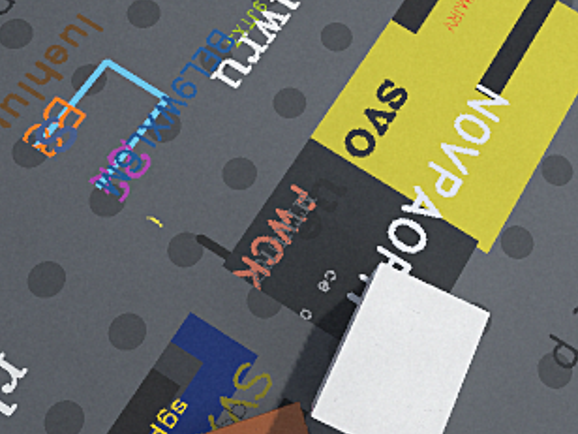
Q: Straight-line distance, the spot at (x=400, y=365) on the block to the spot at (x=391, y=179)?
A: 97 millimeters
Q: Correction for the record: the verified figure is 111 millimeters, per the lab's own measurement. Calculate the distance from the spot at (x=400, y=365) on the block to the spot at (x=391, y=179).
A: 111 millimeters
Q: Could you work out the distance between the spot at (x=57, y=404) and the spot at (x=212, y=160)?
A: 148 millimeters
